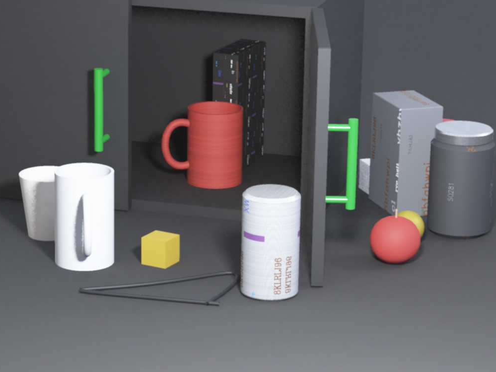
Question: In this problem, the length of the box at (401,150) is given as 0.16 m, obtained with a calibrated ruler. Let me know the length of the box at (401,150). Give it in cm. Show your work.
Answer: True span ≈ 16.0 cm (your figure)
So the length is 16.0 cm.
